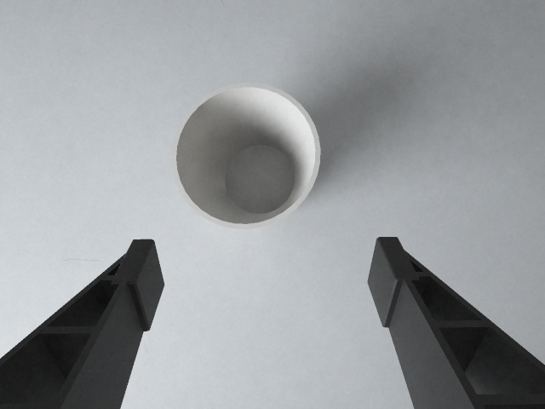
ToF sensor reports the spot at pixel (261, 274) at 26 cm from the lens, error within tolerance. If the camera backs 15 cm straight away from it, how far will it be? 41 cm
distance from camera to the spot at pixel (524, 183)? 25.3 cm
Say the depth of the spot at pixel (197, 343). 25.7 cm
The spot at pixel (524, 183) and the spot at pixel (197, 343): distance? 26.9 cm
